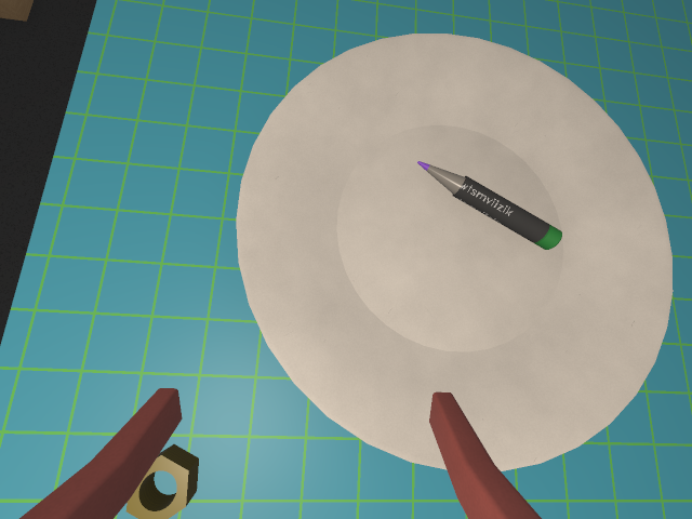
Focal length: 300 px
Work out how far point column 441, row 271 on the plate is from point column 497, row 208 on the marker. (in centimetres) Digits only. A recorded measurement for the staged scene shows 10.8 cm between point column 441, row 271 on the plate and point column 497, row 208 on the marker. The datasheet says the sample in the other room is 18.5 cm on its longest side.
10.8
